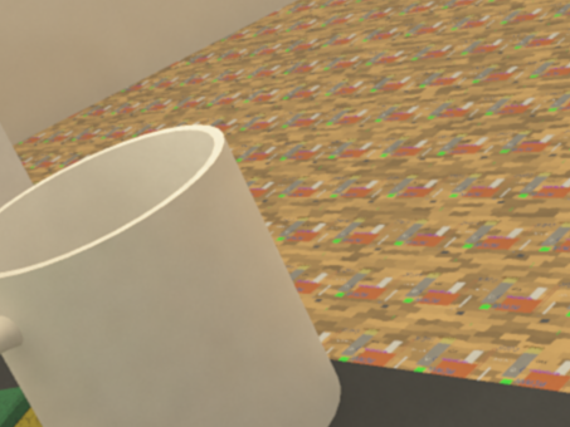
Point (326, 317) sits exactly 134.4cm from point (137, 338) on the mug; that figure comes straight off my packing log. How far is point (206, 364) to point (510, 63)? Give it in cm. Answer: ~193.9cm
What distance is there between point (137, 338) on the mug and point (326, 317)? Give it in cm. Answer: 134.4cm
